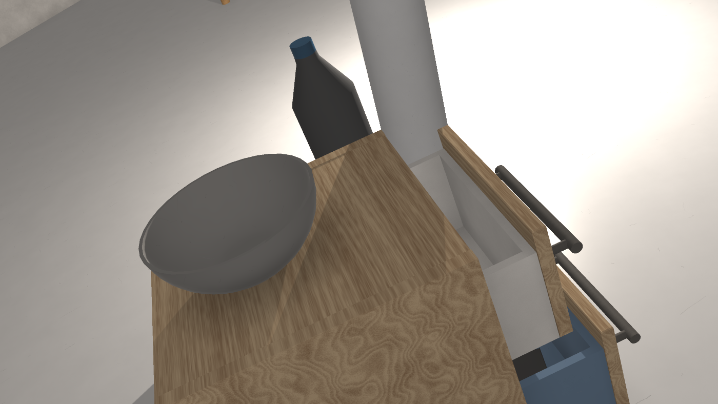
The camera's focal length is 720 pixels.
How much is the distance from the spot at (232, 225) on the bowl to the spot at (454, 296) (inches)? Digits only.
8.8
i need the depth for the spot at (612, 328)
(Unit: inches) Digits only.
24.1
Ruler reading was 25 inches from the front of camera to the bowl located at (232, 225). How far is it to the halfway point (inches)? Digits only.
12.5
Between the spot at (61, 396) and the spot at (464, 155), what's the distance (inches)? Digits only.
27.4
